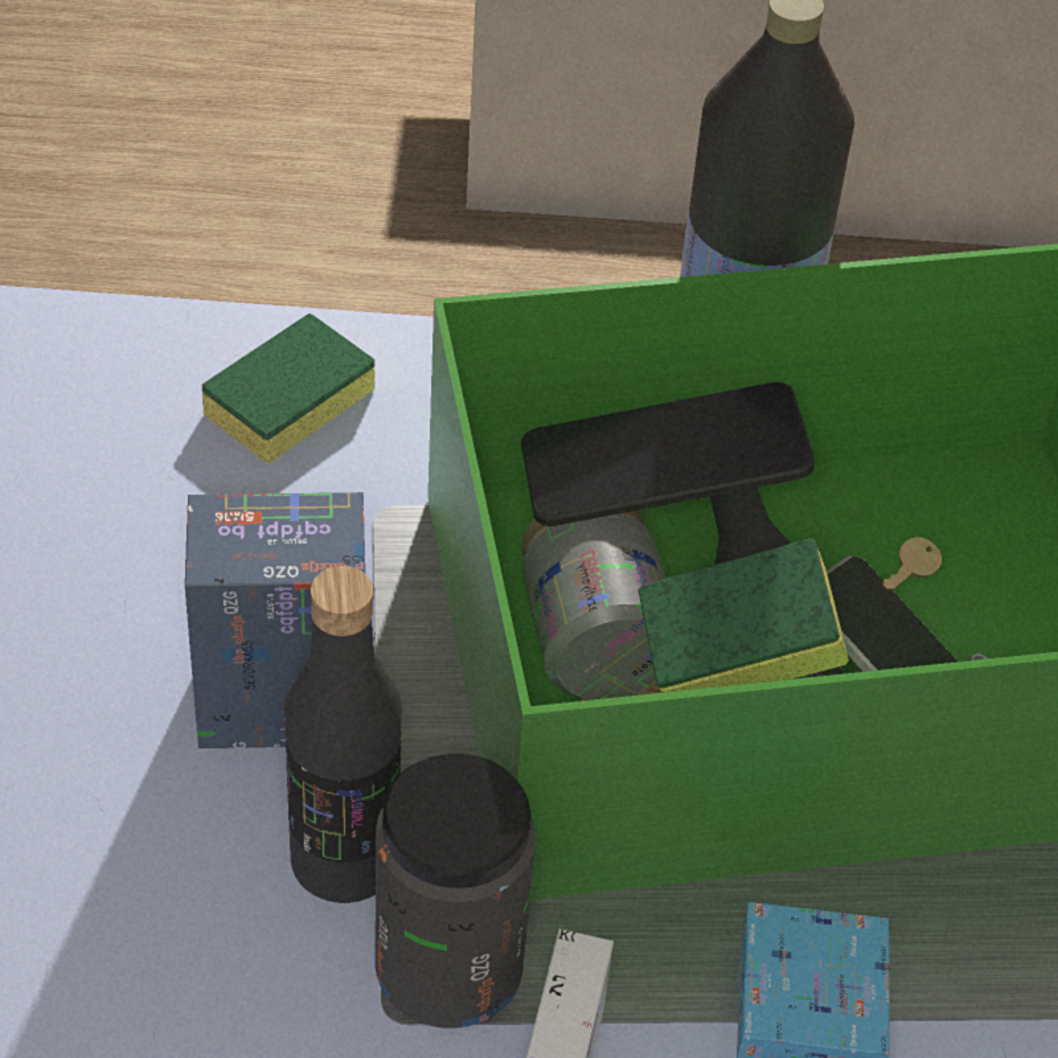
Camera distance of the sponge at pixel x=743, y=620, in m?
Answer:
approximately 1.26 metres
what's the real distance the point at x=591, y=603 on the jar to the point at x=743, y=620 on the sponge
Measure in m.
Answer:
approximately 0.09 metres
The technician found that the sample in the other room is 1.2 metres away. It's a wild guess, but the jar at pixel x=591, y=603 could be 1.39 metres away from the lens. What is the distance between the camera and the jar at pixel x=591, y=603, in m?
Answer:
approximately 1.32 metres
